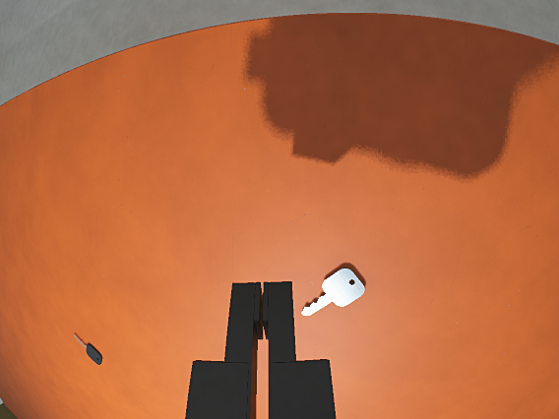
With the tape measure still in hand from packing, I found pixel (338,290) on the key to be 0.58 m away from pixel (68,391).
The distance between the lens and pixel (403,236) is 0.194 m.
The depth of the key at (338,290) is 0.21 m.
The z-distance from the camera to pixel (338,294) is 0.21 m.
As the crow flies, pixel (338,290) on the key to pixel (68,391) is 0.58 m.
